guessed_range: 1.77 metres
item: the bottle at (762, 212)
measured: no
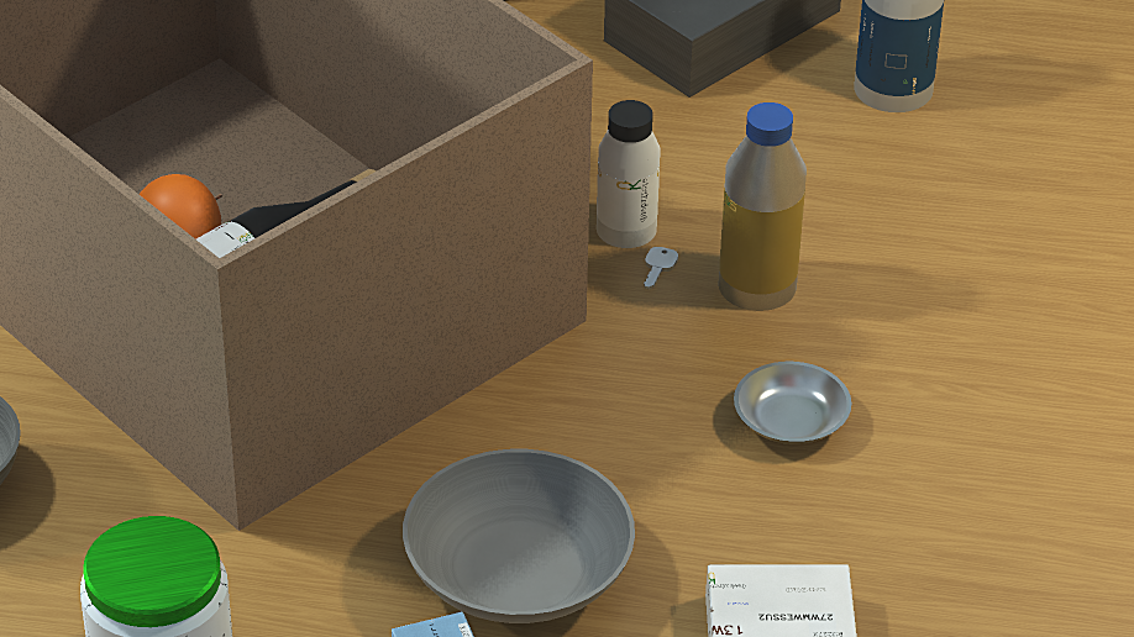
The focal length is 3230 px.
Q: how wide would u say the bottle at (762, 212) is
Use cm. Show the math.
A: Depth ≈ 213.8 cm
Edges: (724, 203), (802, 209)
Span in the image = √((802 − 724)² + (209 − 203)²) = 78 px
True span = depth × span in the image ÷ focal length = 213.8 × 78 ÷ 3230 = 5.2 cm
